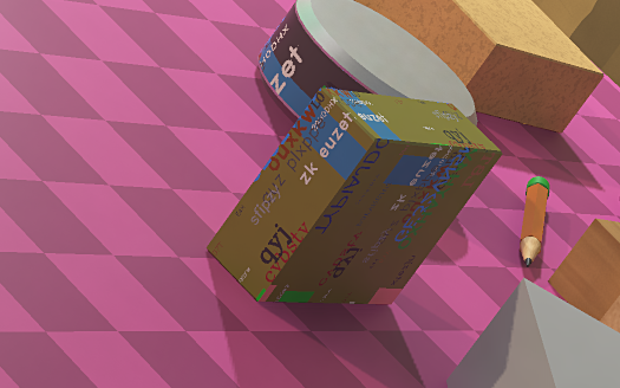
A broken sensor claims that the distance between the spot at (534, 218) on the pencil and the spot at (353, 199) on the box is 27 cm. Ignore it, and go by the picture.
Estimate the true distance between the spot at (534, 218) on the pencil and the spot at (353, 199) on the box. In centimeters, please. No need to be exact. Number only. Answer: 24
